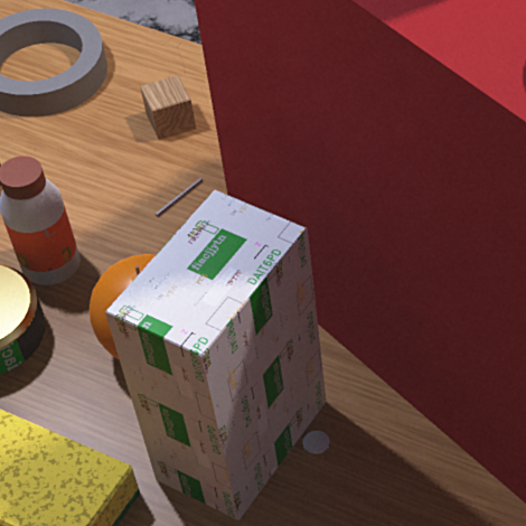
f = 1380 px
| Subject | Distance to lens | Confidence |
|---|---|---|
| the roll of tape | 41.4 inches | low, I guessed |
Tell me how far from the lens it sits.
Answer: Approx. 43.7 inches
